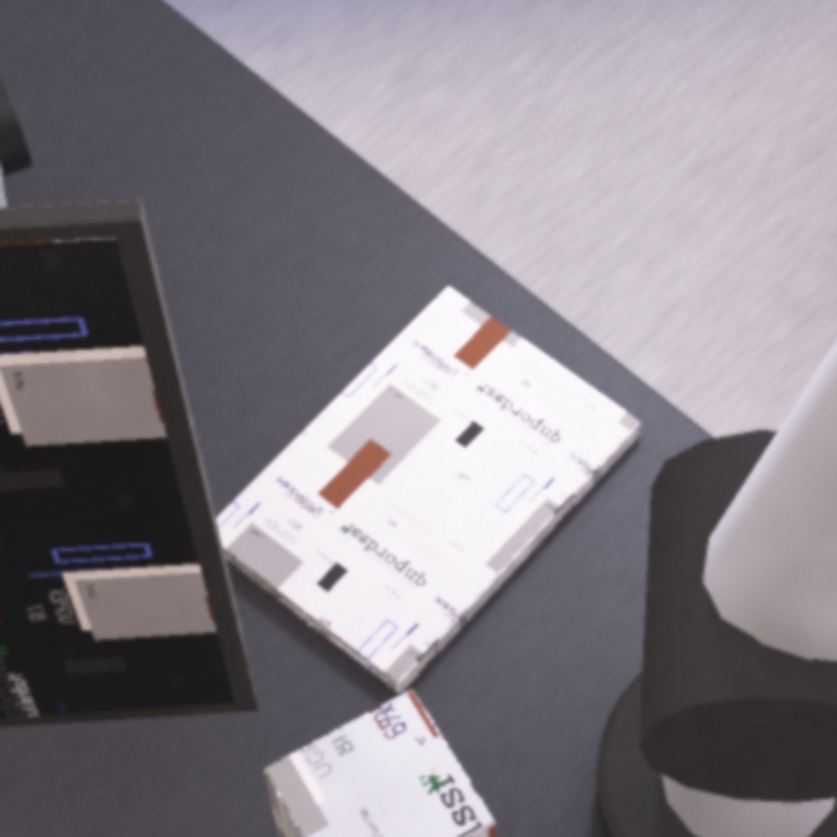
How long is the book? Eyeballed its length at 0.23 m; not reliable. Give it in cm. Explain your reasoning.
Distance ≈ 131.5 cm
Edge pixels: (300, 615), (542, 353)
Apparent size = √((542 − 300)² + (615 − 353)²) = 357 px
Focal length ≈ 2610 px
Actual size = distance × apparent size / focal length = 131.5 × 357 / 2610 = 18.0 cm
